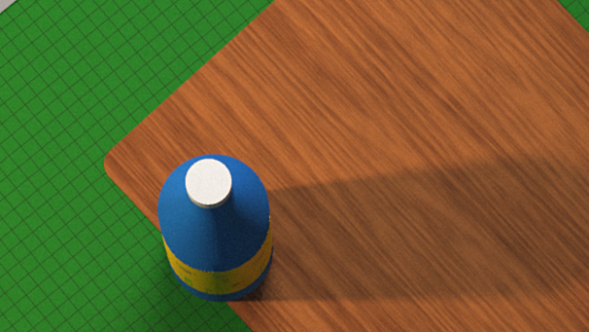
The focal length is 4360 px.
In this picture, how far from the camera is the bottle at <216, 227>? about 2.92 metres
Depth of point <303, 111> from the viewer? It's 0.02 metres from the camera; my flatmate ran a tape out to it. 0.02 metres can't be right. It looks like about 3.16 metres.
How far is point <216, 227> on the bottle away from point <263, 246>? about 0.1 metres
